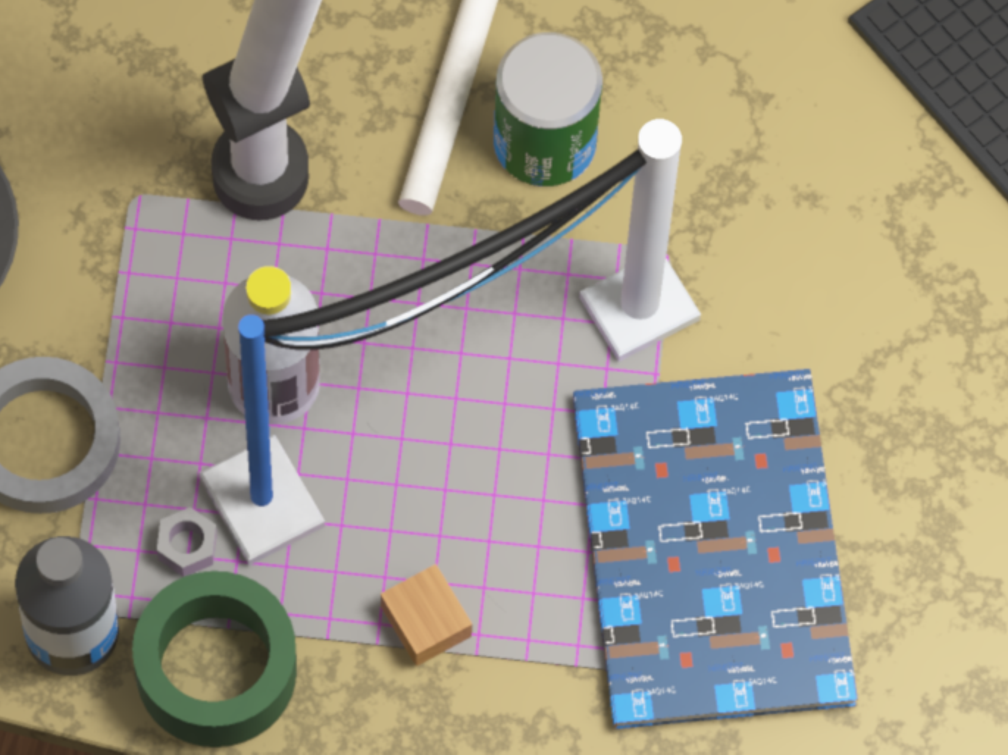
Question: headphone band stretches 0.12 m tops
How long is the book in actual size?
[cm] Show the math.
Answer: Distance ≈ 350.8 cm
Edge pixels: (694, 380), (735, 717)
Span in the image = √((735 − 694)² + (717 − 380)²) = 339 px
Focal length ≈ 5090 px
Real span = distance × span in the image ÷ focal length = 350.8 × 339 ÷ 5090 = 23.4 cm
